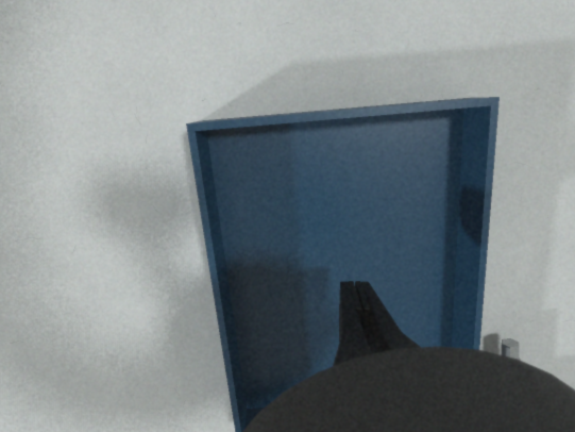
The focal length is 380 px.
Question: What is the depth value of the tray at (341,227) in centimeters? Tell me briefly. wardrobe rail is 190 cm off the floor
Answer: The distance between the lens and the tray at (341,227) is 19.7 centimeters.

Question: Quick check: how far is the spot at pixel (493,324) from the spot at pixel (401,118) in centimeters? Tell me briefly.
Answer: Straight-line distance, the spot at pixel (493,324) to the spot at pixel (401,118): 13.1 centimeters.

